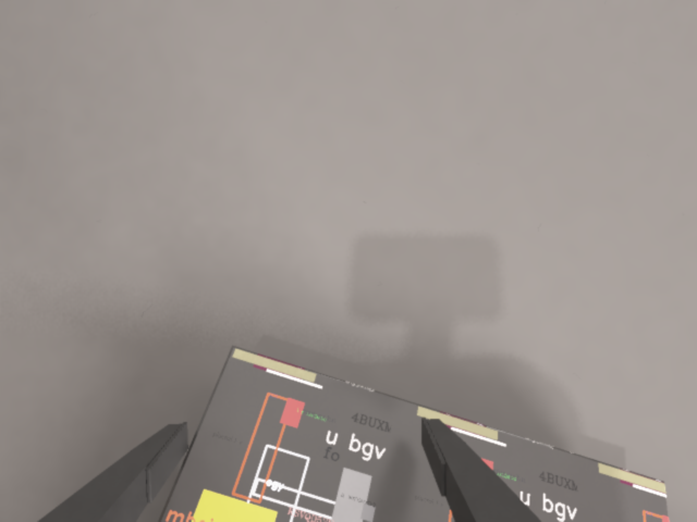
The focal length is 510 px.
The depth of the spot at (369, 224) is 8.9 in.
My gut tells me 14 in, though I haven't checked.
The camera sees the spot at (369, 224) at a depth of 8.9 in.
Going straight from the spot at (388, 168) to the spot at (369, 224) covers 1.5 in.
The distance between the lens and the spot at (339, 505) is 5.2 in.
